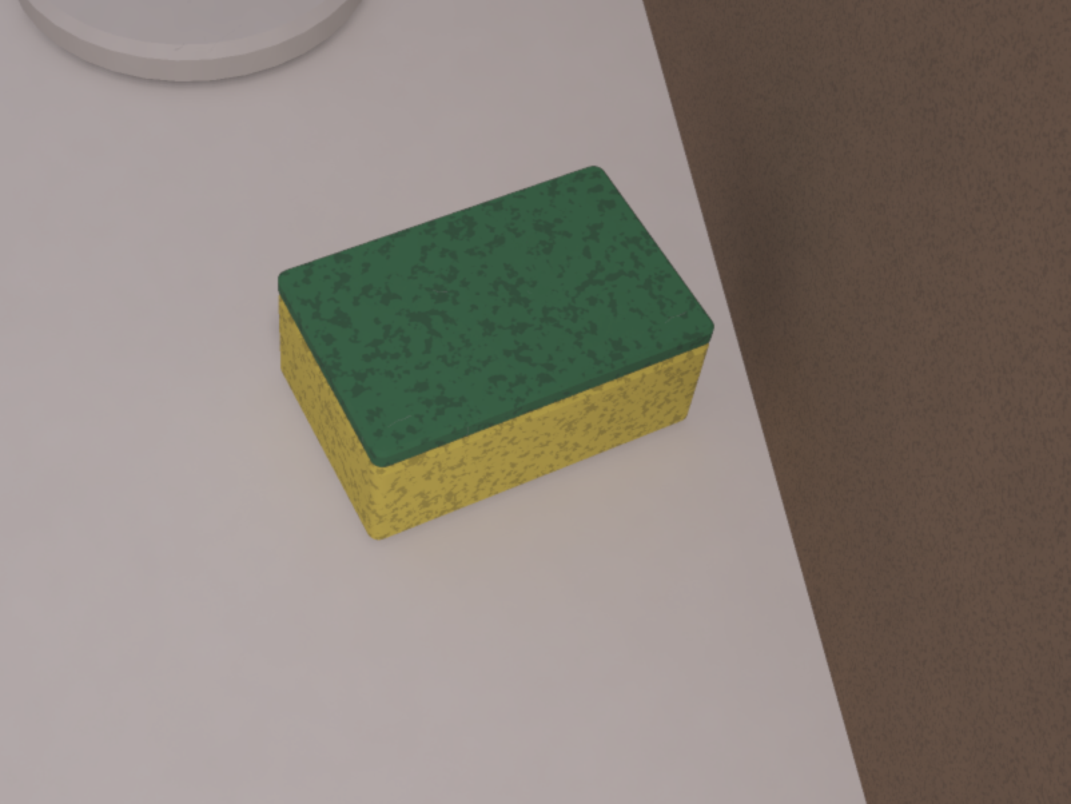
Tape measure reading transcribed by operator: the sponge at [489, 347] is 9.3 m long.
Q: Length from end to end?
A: 9.3 m can't be right. It looks like about 9.3 cm.
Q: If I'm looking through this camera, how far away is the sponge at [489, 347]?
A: Looks like 37.8 cm.
